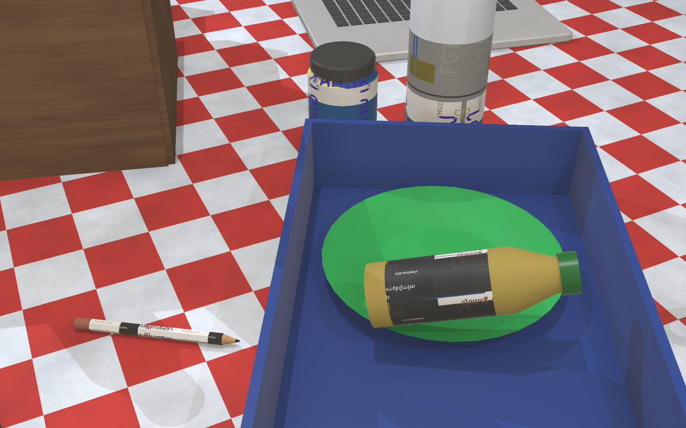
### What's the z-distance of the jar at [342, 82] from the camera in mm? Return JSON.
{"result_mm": 748}

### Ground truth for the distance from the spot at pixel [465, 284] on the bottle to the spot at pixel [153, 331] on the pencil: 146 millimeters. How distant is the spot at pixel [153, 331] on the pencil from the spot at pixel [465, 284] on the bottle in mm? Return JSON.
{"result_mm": 146}

